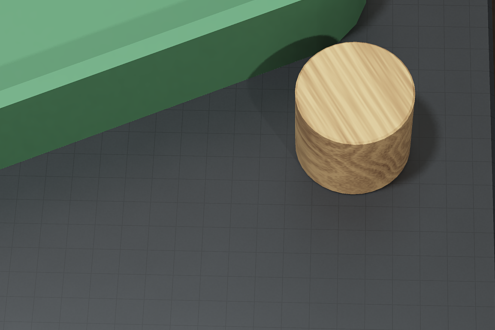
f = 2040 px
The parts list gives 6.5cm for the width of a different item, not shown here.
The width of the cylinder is 4.5cm.
